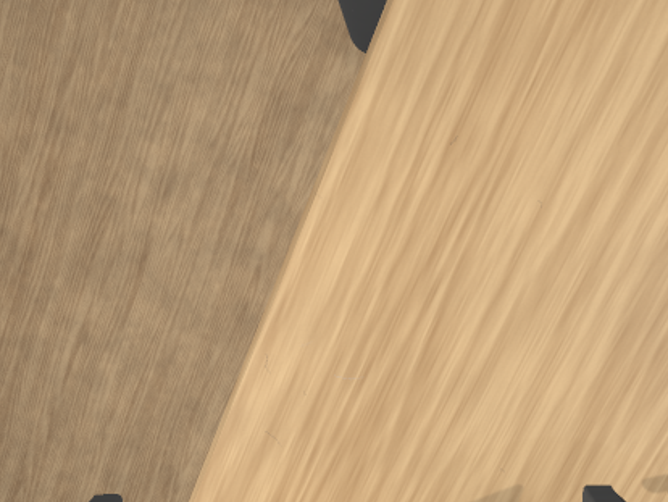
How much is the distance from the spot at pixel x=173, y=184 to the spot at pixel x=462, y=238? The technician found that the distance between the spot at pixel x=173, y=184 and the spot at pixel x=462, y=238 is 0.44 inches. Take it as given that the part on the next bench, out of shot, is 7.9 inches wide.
0.44 inches can't be right. It looks like about 35.5 inches.
